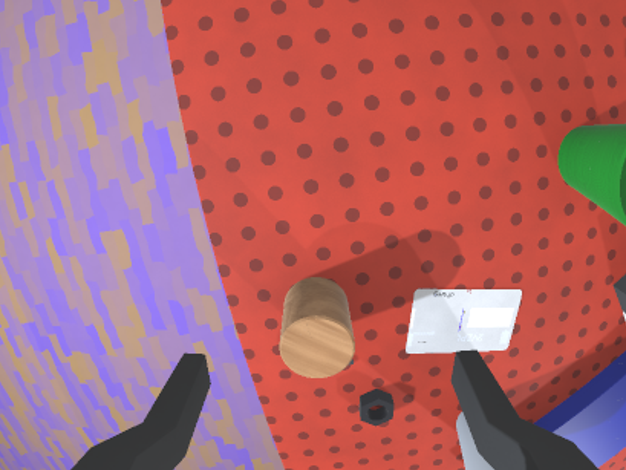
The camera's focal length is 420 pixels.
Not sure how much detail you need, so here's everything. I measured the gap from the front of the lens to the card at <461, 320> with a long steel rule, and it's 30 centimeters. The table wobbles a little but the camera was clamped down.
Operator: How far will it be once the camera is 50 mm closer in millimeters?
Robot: 250 mm
